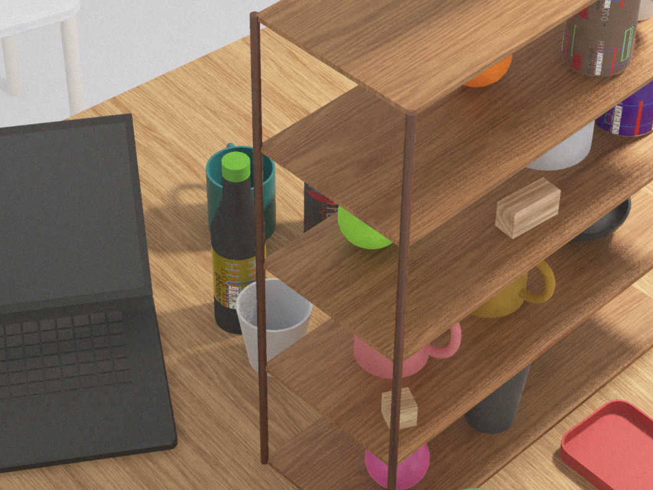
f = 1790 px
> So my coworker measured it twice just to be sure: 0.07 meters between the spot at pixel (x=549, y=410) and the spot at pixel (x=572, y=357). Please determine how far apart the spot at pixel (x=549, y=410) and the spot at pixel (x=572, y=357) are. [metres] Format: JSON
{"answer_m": 0.07}
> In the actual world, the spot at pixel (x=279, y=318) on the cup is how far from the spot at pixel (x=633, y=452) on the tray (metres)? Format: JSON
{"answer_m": 0.34}
